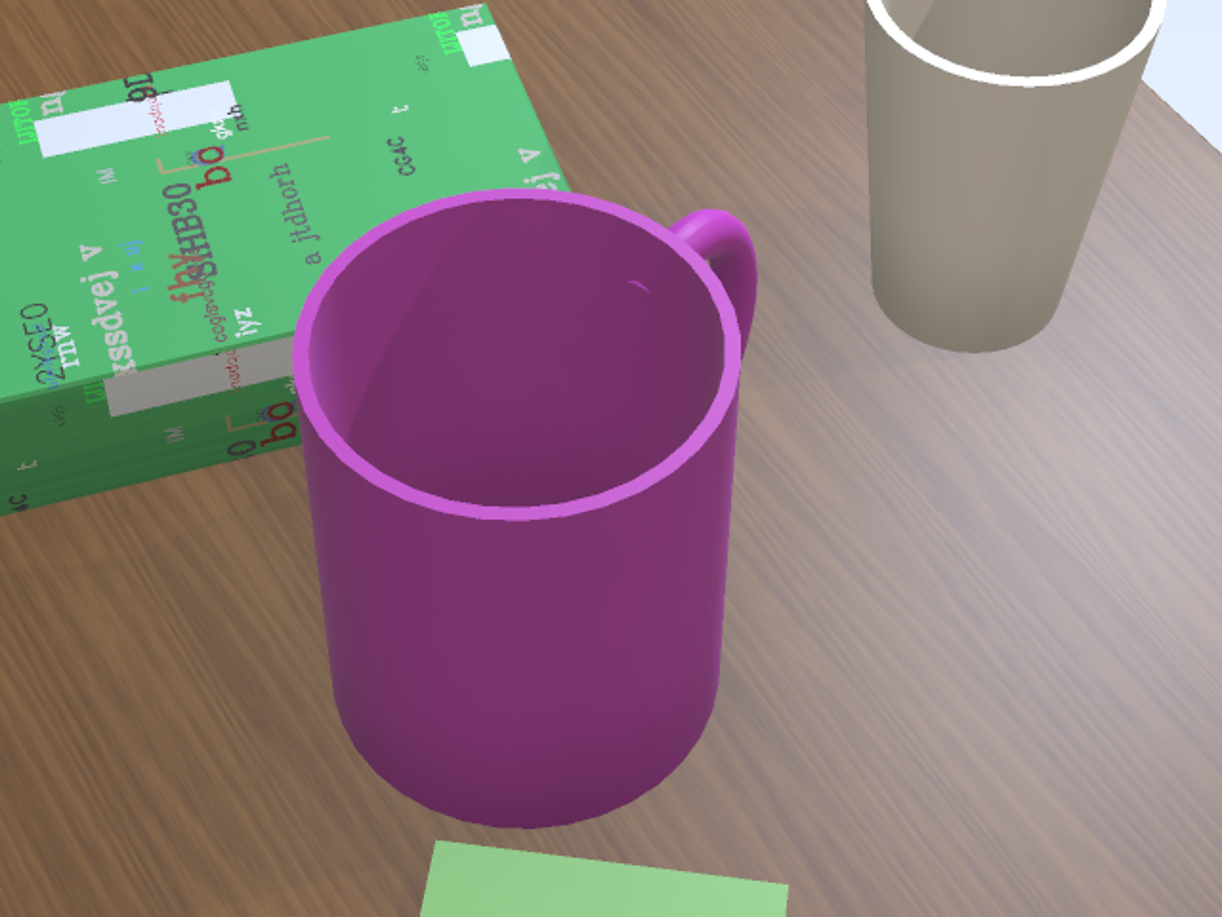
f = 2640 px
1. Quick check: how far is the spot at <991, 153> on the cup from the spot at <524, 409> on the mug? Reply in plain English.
Just about 4.5 in.
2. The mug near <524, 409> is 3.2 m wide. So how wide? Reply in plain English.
Roughly 3.2 in. The 3.2 m figure must have the wrong number or unit.
